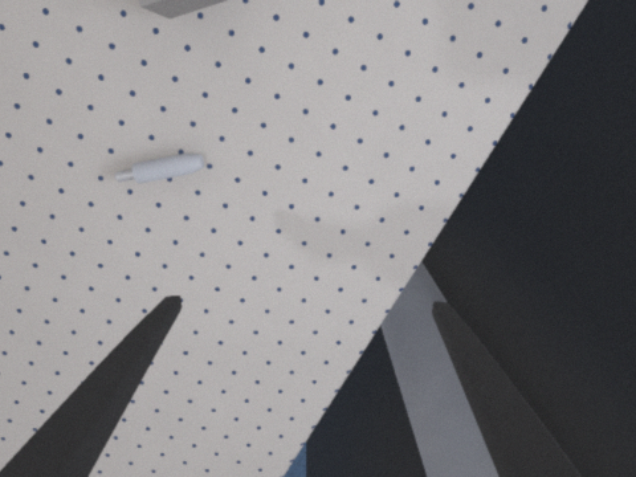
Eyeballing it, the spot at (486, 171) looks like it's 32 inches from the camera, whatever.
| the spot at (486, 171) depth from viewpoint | 29.9 inches |
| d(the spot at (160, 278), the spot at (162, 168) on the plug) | 2.7 inches |
